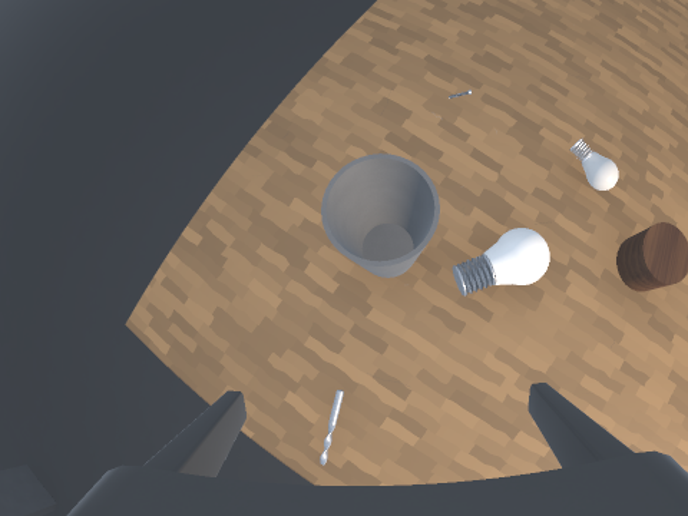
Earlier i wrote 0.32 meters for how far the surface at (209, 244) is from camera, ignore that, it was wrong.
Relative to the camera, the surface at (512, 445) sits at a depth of 0.29 meters.
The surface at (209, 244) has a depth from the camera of 0.36 meters.
